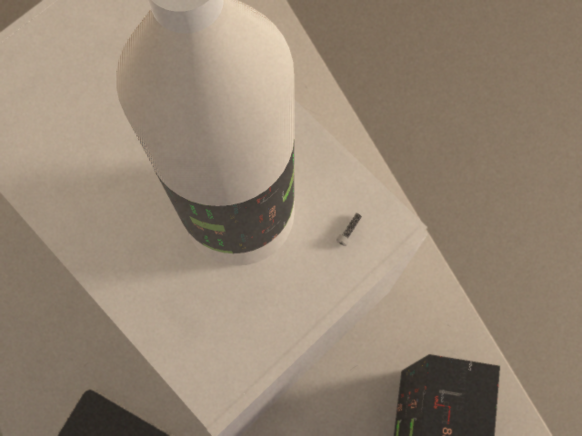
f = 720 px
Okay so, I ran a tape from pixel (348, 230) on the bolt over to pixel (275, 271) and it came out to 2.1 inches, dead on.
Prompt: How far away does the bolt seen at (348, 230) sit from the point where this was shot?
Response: 18.2 inches.

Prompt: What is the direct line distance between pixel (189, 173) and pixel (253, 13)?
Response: 2.8 inches.

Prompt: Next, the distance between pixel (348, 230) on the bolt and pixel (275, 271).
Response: 2.1 inches.

